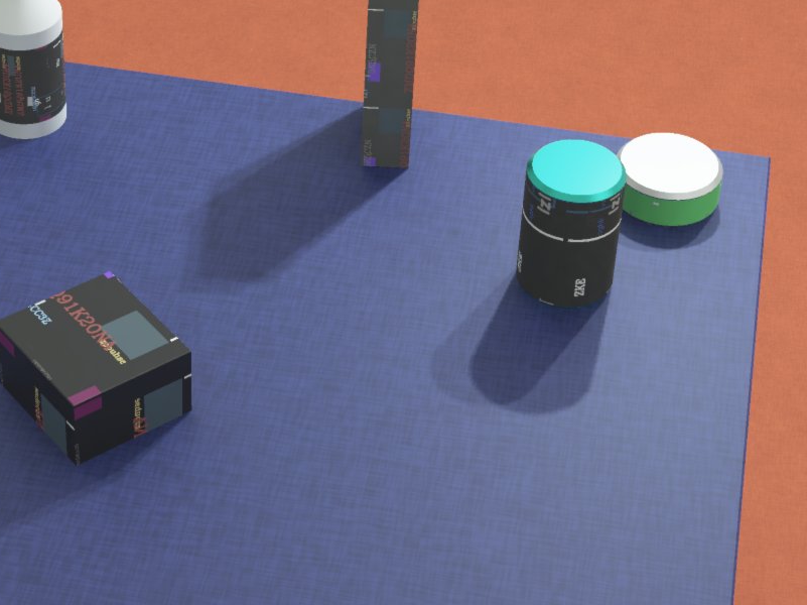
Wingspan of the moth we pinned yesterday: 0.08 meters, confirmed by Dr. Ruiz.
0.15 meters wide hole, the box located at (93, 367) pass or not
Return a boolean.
True

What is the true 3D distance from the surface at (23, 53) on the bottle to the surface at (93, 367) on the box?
Around 0.35 meters

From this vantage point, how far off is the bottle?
Around 1.96 meters

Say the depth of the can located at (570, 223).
Around 1.8 meters

